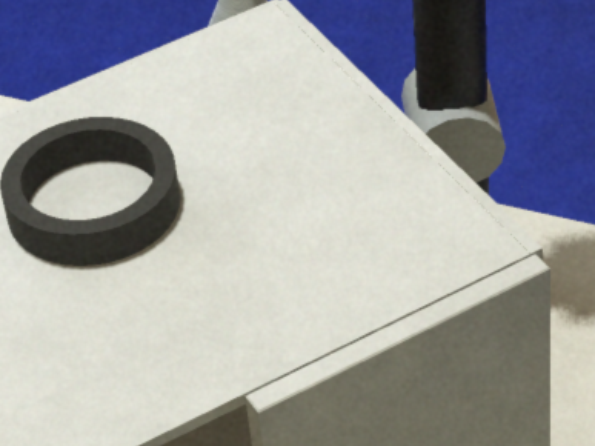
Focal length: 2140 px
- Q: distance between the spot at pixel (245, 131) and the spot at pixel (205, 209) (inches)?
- It comes to 3 inches.
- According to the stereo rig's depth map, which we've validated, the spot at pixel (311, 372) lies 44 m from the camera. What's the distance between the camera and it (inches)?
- I think there's been a mix-up: it looks like 44 inches, not 44 m.
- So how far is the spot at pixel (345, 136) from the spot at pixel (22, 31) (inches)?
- It comes to 75 inches.
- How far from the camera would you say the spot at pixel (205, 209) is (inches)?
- Estimated at 48 inches.
